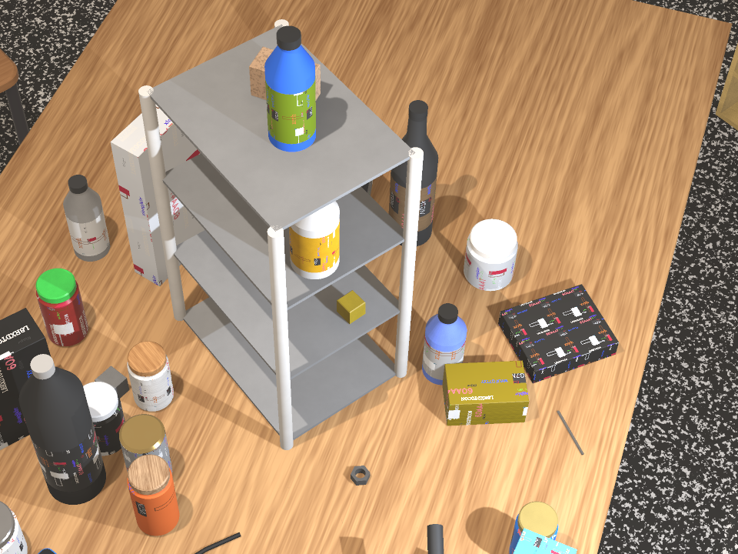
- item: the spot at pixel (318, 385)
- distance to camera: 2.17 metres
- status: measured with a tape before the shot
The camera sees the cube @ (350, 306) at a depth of 2.02 metres.
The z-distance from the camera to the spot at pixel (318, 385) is 2.17 metres.
